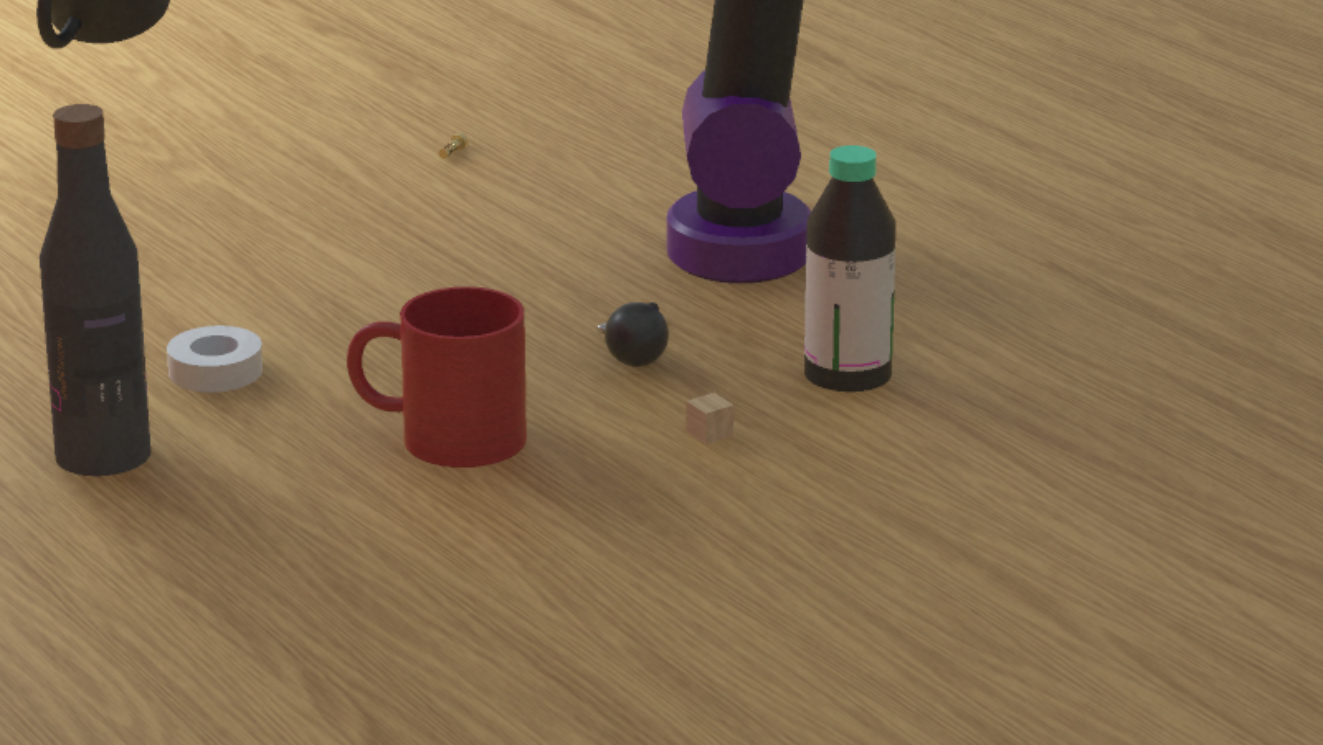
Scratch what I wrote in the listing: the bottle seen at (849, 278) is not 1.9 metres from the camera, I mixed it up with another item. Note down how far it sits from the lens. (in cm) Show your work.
True size ≈ 16.3 cm
Edges: (848, 390), (853, 146)
Size in the image = √((853 − 848)² + (390 − 146)²) = 244 px
Focal length ≈ 3370 px
Distance = focal length × true size ÷ size in the image = 3370 × 16.3 ÷ 244 = 225.1 cm
